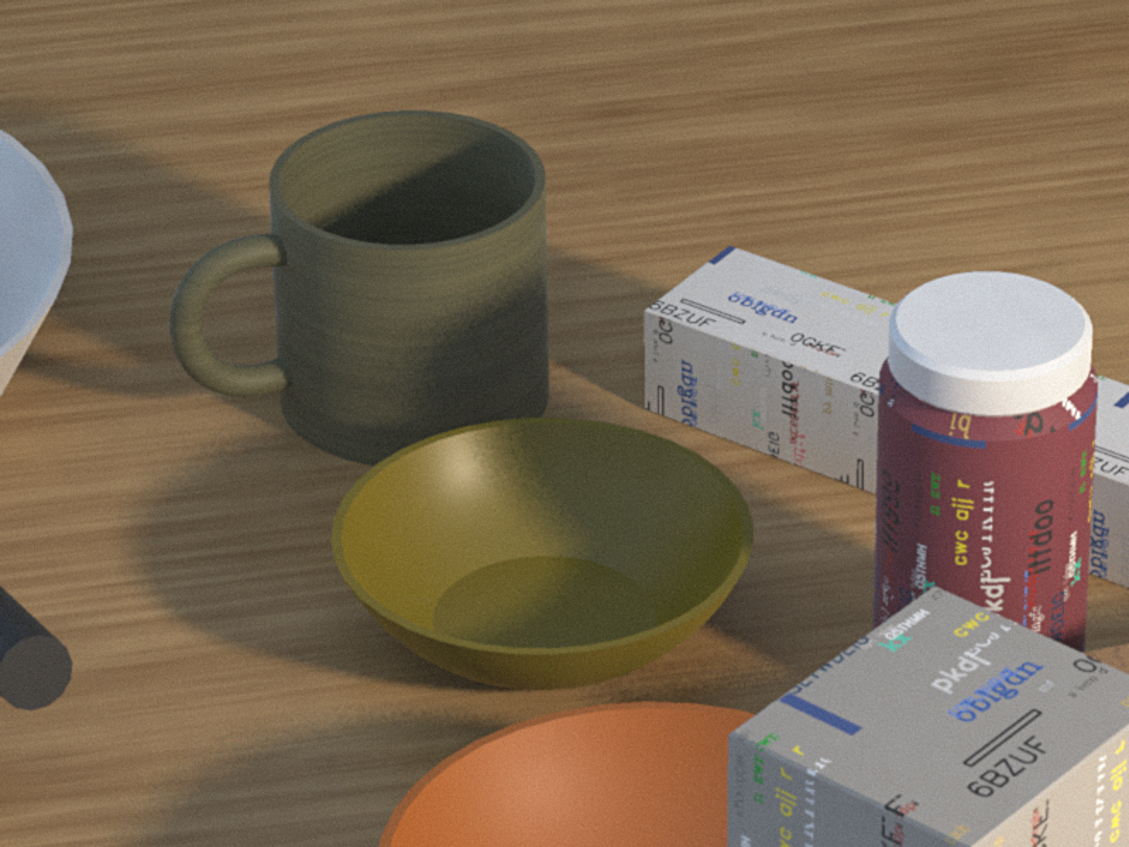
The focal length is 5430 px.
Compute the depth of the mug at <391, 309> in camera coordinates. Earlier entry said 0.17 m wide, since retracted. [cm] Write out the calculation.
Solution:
True size ≈ 11.5 cm
Endpoints: (175, 291), (547, 285)
Apparent size = √((547 - 175)² + (291 - 285)²) = 372 px
Depth = focal length · true size / apparent size = 5430 · 11.5 / 372 = 167.9 cm
